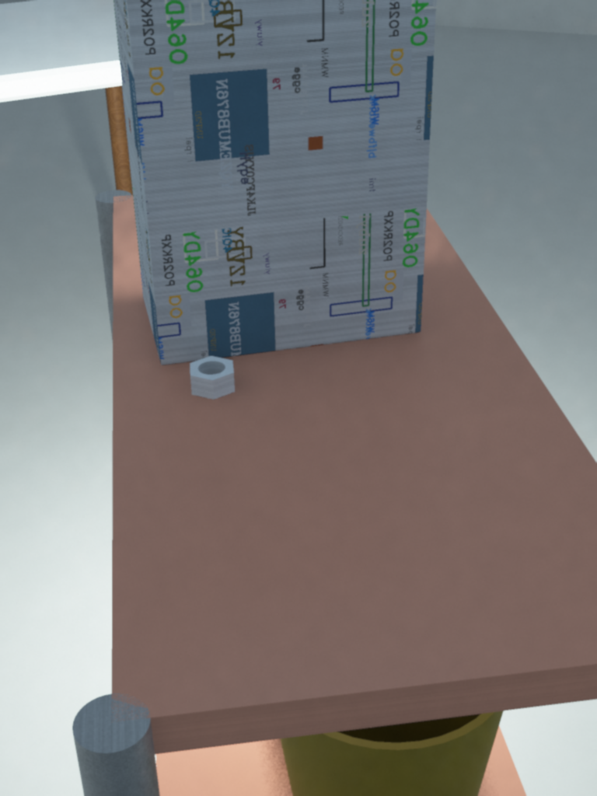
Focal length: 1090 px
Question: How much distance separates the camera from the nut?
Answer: 0.399 meters

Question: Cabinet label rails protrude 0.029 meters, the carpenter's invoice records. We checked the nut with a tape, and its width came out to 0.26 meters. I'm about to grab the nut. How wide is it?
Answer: 0.26 meters can't be right. It looks like about 0.016 meters.

